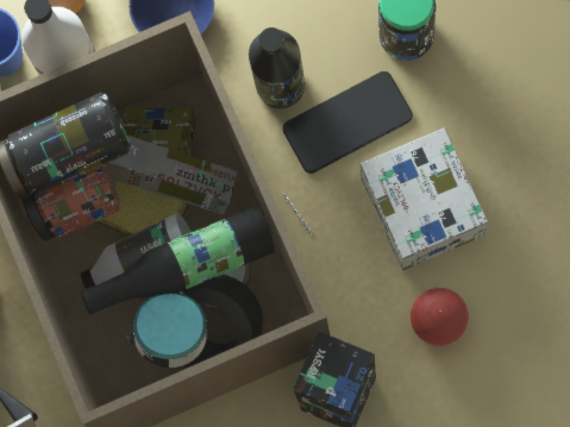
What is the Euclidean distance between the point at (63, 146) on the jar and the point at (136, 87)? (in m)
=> ~0.22 m
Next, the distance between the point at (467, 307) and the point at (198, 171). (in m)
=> ~0.37 m
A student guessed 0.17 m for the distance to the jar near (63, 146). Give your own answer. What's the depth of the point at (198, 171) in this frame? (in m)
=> ~2.5 m
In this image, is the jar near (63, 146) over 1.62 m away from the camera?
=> yes
